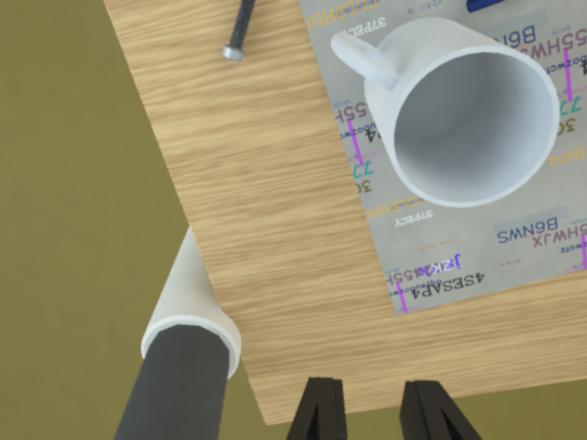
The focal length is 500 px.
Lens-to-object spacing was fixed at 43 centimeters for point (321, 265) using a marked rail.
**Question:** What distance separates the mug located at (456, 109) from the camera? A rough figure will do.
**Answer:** 36 centimeters

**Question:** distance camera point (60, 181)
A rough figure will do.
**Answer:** 142 centimeters

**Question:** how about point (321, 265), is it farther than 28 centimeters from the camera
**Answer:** yes

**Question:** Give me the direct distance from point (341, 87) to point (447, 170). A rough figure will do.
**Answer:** 10 centimeters

